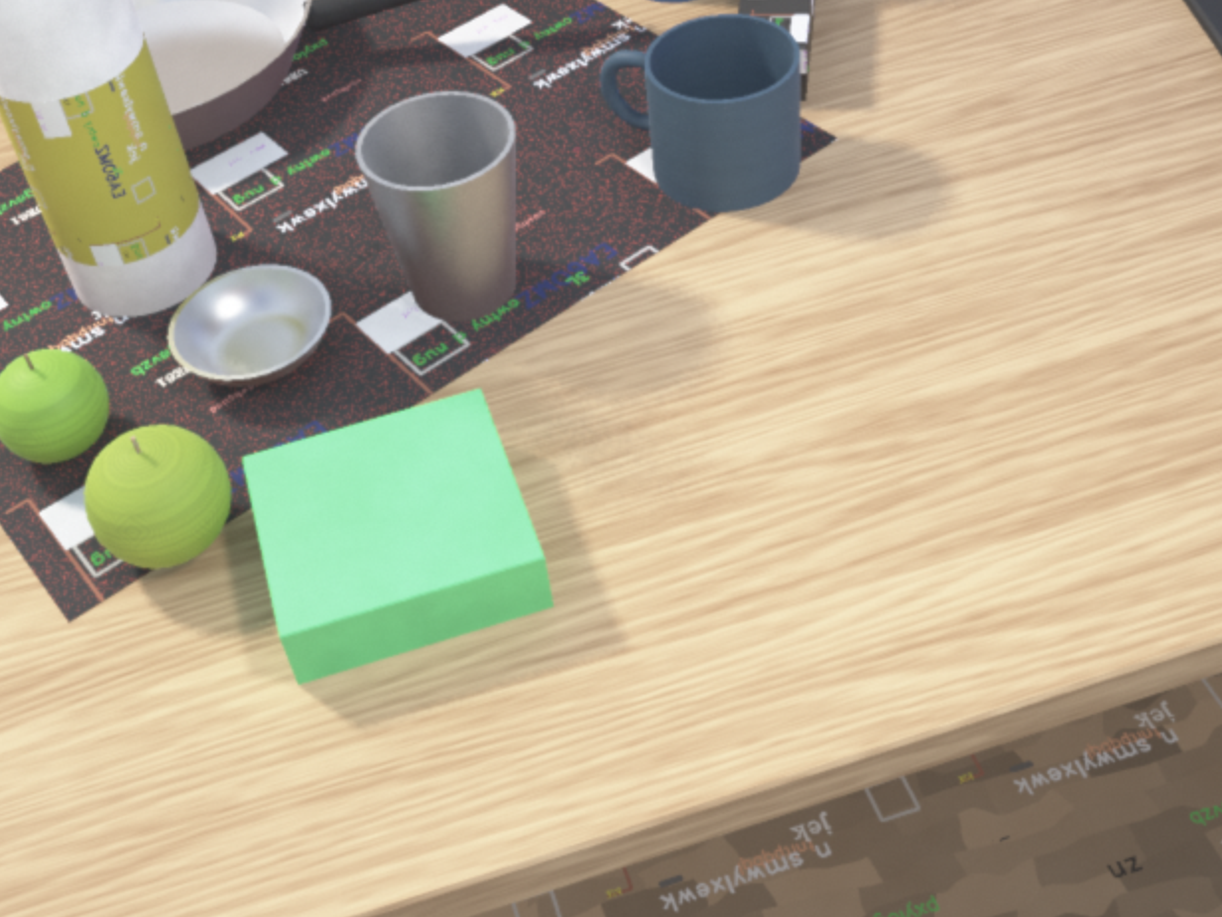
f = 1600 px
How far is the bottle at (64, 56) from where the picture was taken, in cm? 81.7 cm.
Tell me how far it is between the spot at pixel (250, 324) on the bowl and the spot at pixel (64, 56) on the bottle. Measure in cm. 18.5 cm.
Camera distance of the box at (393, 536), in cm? 74.3 cm.
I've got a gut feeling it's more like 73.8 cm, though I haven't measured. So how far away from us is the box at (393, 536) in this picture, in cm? 74.3 cm.
